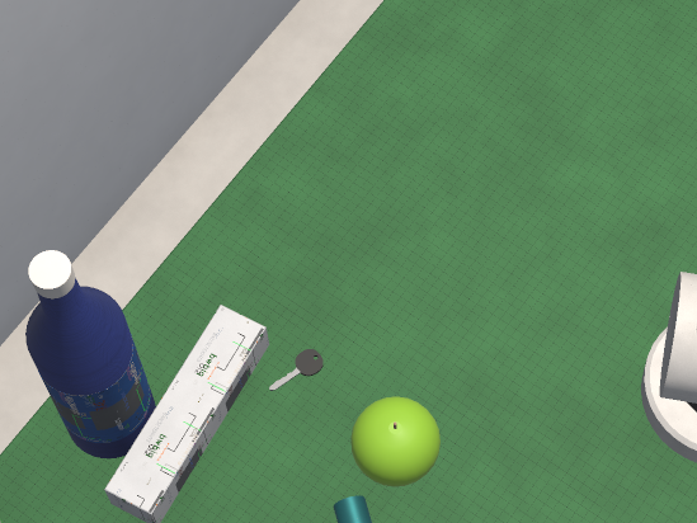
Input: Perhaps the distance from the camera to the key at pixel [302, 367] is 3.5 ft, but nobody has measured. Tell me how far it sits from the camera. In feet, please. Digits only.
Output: 5.4
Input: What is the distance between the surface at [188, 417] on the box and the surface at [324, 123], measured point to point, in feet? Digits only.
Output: 1
